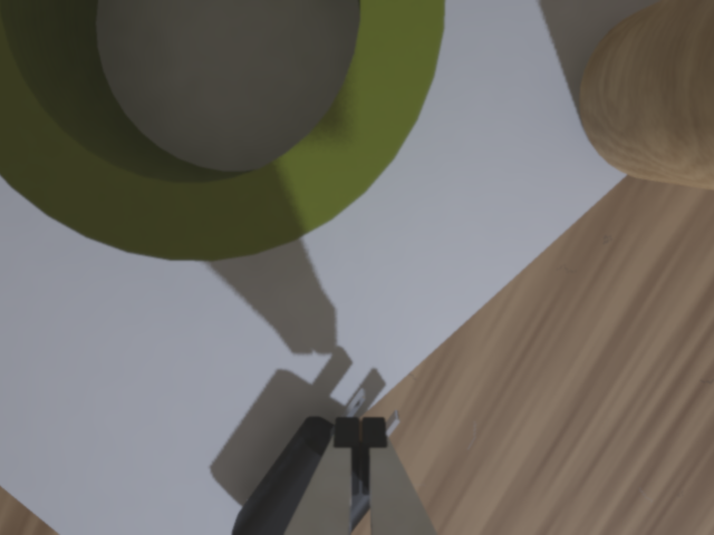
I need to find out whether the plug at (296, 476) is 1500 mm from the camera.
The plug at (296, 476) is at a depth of 181 mm.
